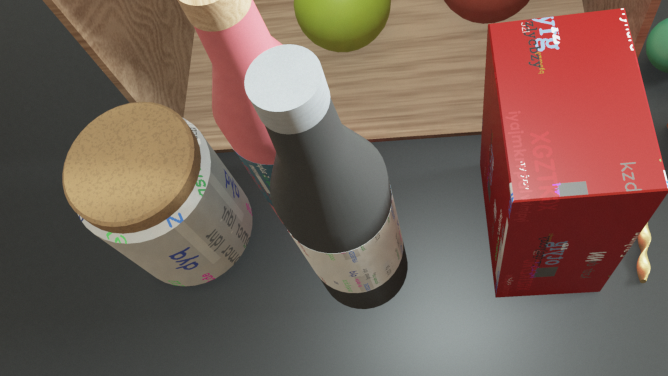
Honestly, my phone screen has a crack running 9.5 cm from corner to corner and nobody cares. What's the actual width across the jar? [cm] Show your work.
Depth ≈ 40.1 cm
Opposite edges: (119, 251), (202, 135)
Size in pixels = √((202 - 119)² + (251 - 135)²) = 143 px
Focal length ≈ 660 px
Real size = depth · size in pixels / focal length = 40.1 · 143 / 660 = 8.7 cm
